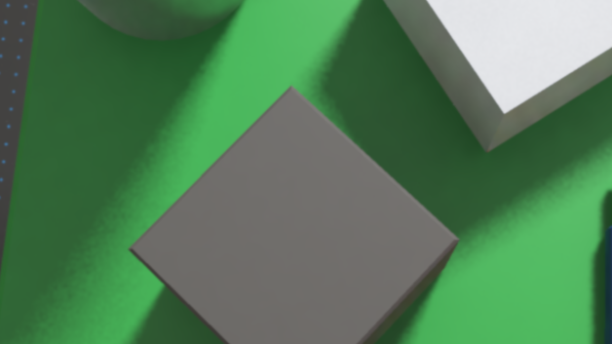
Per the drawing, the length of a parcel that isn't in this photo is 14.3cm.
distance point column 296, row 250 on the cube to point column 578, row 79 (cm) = 7.6
